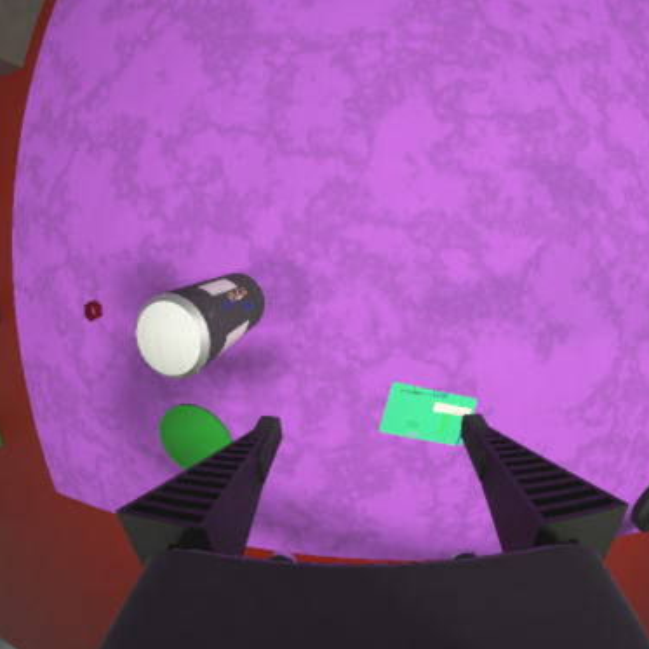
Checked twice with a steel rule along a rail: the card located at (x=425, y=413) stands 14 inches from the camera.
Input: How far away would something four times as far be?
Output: 56 inches
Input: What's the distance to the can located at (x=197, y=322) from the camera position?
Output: 8 inches
